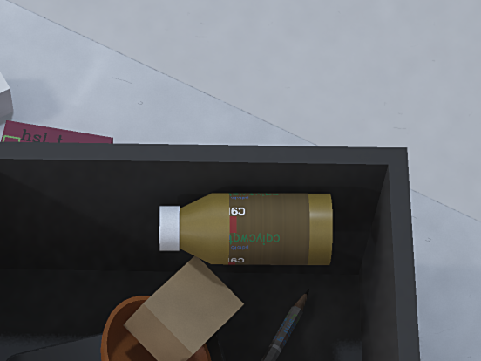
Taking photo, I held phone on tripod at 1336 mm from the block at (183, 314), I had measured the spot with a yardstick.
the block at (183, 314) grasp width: 59 mm
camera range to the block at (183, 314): 1336 mm
